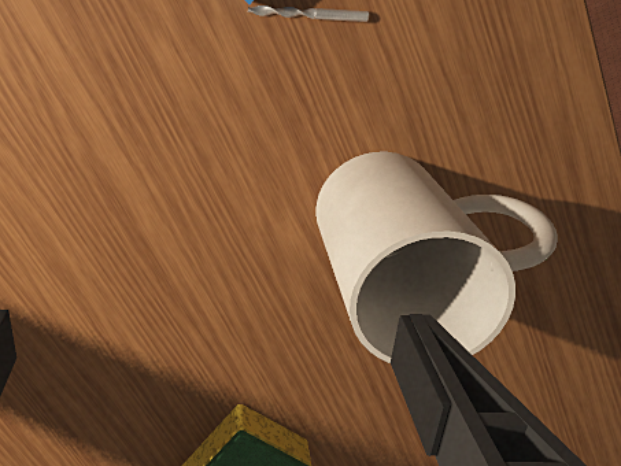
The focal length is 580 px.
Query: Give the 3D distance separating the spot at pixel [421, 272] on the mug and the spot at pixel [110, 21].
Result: About 0.229 meters.
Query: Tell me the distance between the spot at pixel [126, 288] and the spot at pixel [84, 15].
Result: About 0.175 meters.
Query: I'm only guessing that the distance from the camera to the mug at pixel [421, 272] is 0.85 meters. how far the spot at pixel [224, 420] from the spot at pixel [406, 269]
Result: About 0.18 meters.
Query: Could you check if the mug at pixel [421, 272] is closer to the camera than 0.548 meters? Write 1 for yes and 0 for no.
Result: 1
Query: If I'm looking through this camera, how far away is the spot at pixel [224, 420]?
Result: About 0.434 meters.
